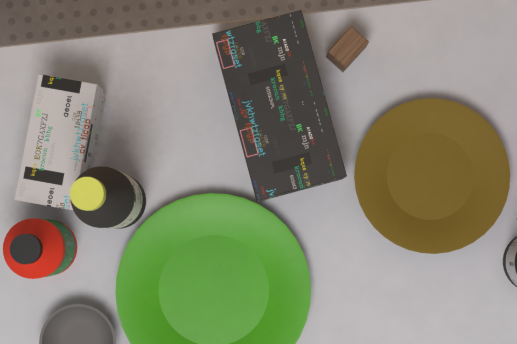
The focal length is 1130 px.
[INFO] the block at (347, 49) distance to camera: 47 in.
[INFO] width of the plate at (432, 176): 7 in.
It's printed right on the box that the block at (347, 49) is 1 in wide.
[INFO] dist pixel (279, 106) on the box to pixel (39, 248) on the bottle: 11 in.
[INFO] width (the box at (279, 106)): 4 in.
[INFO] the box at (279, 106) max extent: 7 in.
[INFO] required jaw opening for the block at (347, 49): 1 in.
